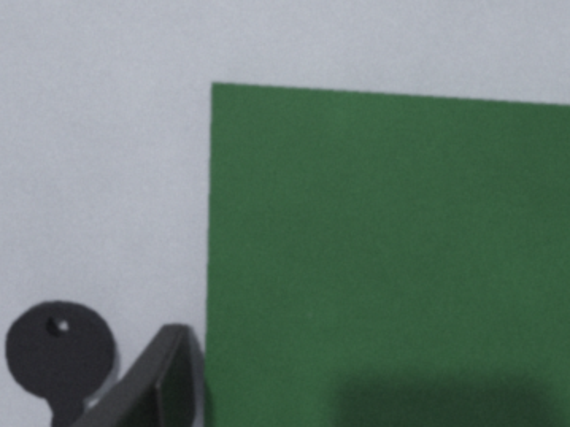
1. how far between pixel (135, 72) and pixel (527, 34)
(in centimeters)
6.6 cm
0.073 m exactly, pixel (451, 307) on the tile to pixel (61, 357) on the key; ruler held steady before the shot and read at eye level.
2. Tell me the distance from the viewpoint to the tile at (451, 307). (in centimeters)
9.1 cm
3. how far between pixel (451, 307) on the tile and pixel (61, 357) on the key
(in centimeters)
7.3 cm
